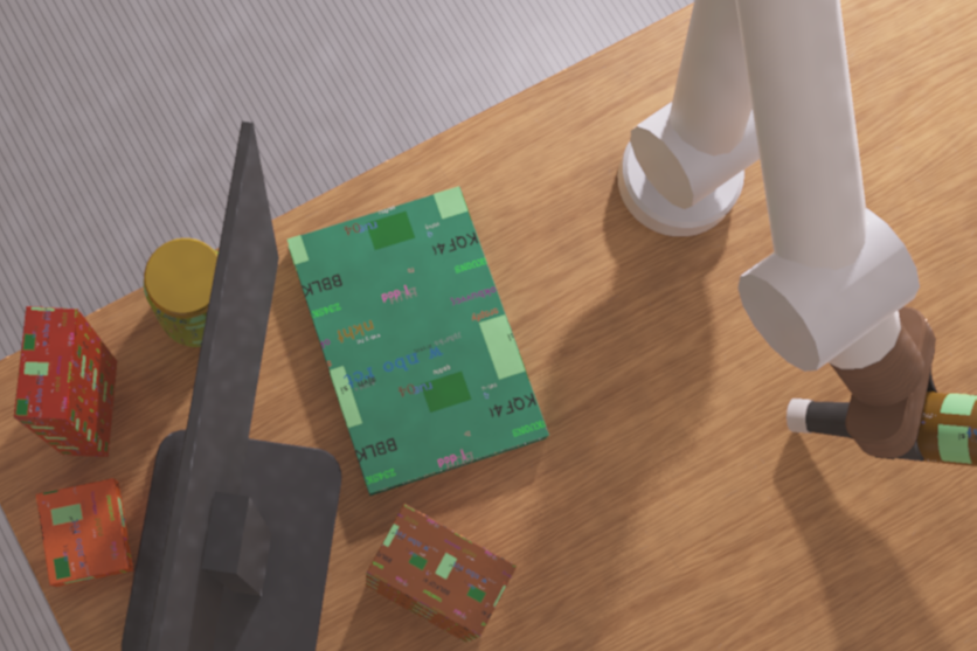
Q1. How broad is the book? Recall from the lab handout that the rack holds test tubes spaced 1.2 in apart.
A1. For the book, the width is 6.7 in.

